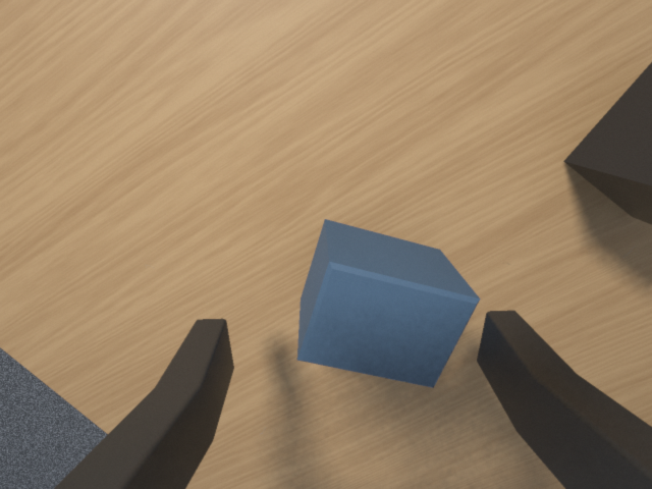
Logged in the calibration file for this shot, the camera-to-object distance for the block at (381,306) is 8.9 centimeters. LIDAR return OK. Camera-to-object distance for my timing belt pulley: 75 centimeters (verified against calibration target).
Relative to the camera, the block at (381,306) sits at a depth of 8.9 centimeters.
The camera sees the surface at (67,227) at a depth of 11.3 centimeters.
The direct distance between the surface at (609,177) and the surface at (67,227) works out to 15.7 centimeters.
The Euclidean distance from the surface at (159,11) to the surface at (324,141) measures 5.2 centimeters.
